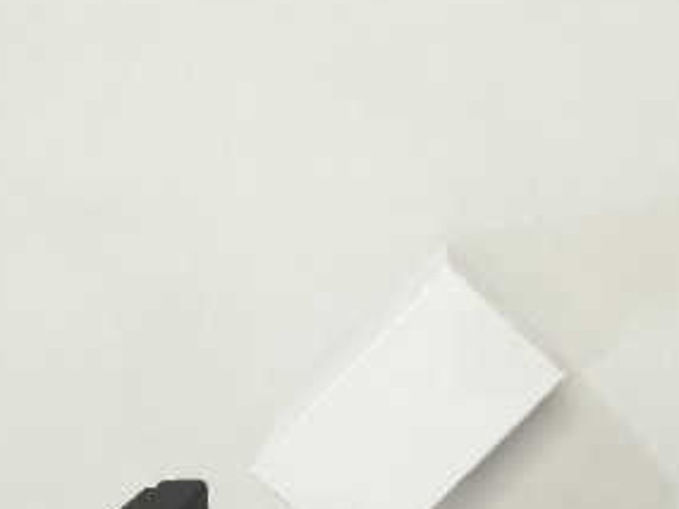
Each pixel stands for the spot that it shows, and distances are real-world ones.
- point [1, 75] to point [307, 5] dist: 9.2cm
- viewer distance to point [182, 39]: 29.5cm
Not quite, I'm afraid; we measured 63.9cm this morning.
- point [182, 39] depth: 63.9cm
